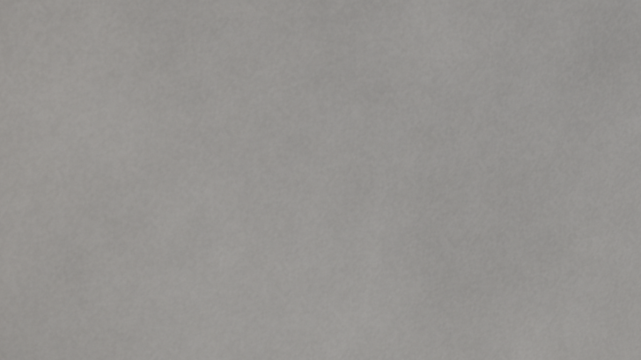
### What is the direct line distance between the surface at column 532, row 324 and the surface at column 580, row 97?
3.9 cm

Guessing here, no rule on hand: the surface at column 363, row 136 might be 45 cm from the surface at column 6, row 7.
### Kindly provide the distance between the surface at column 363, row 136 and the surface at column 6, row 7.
6.5 cm

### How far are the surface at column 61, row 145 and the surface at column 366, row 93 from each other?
5 cm

